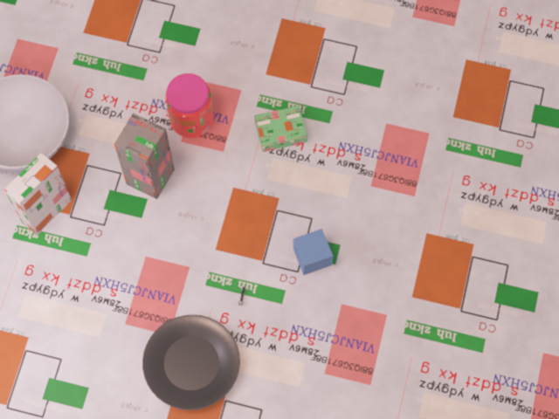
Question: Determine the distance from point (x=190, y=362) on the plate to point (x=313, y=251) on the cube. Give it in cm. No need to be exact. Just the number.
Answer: 30

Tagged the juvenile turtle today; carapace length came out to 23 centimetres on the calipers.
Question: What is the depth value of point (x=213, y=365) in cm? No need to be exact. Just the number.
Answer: 236

